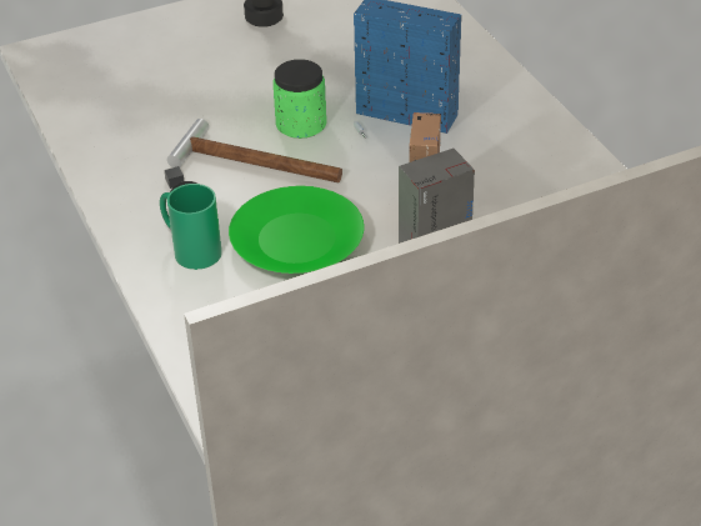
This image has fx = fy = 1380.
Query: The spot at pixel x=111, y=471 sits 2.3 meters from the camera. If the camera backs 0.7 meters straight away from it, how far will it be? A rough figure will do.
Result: 3 meters
